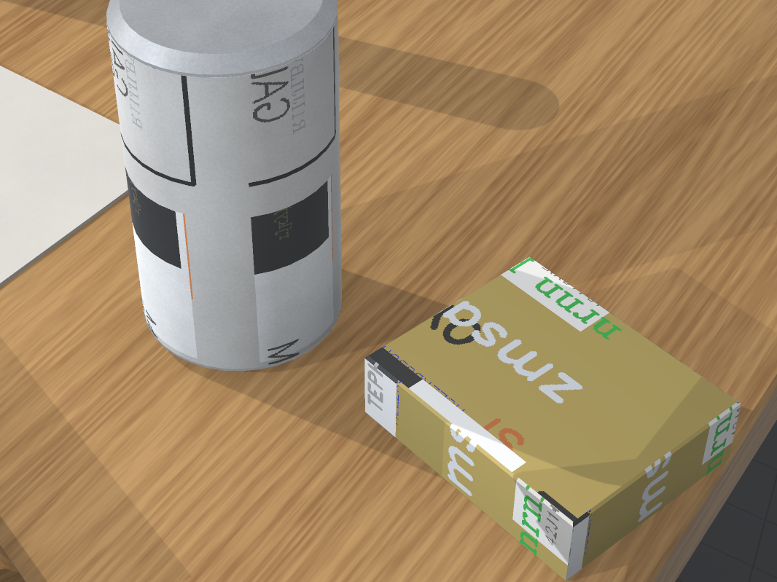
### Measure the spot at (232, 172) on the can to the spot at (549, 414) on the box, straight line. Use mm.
115 mm

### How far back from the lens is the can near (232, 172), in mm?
456 mm

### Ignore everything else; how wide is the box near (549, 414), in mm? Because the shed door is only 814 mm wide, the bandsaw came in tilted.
89 mm

